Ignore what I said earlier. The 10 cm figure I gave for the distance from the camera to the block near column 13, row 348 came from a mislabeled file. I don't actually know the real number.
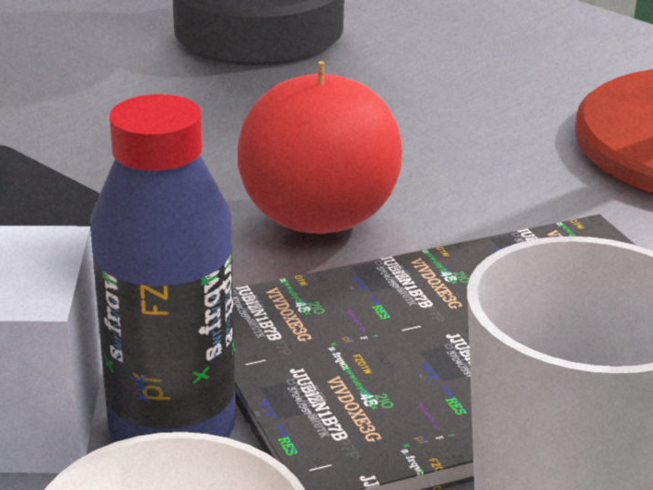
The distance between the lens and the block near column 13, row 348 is 46 cm.
